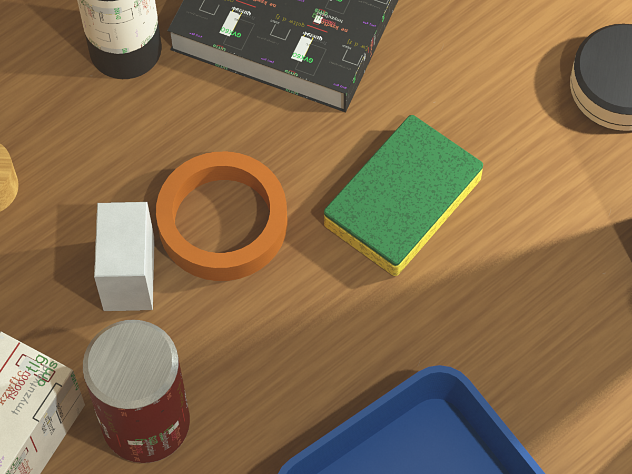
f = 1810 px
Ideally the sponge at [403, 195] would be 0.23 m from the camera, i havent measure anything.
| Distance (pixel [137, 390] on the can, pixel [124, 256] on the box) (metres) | 0.14 |
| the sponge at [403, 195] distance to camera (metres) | 1.4 |
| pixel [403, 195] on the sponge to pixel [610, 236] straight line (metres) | 0.17 |
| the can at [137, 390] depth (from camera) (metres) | 1.23 |
